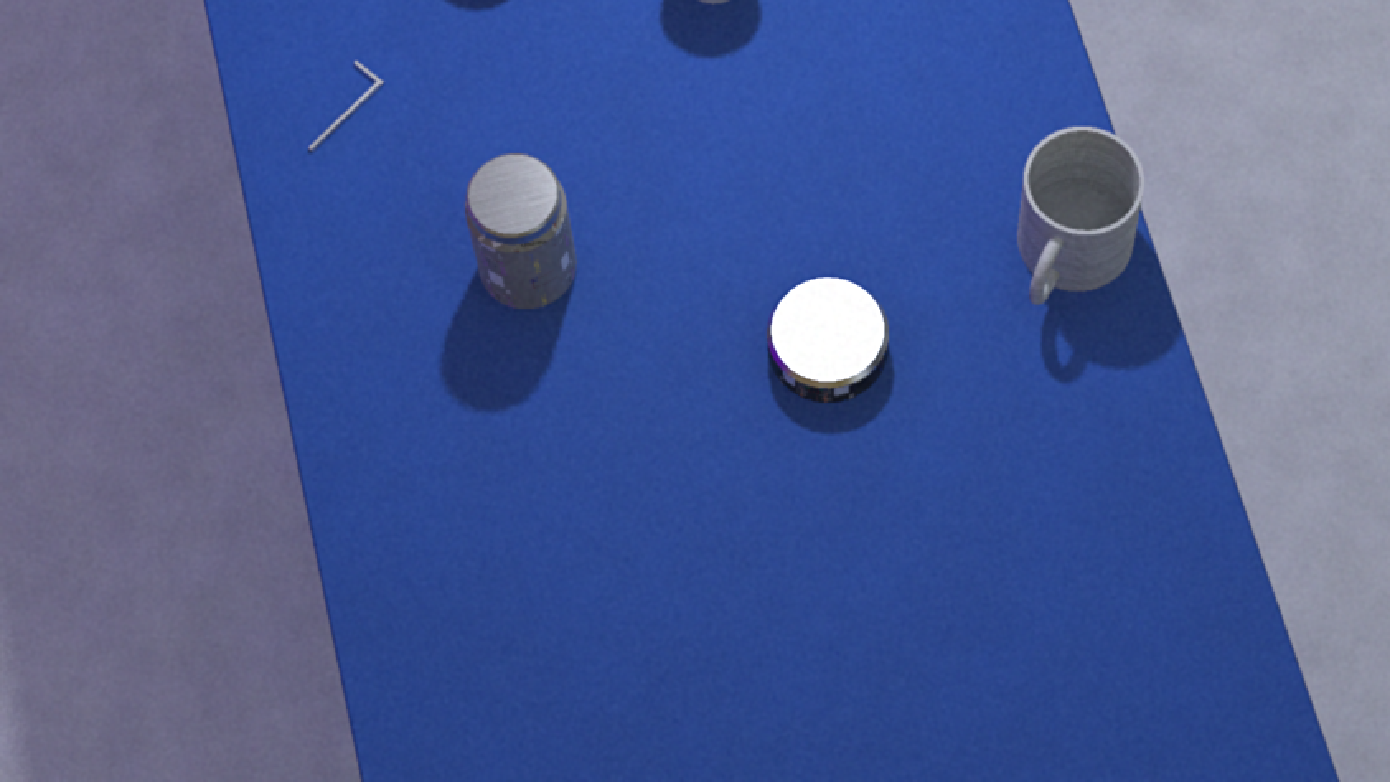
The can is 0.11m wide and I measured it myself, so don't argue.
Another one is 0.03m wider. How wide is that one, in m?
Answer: 0.14
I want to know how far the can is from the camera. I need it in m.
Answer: 2.87
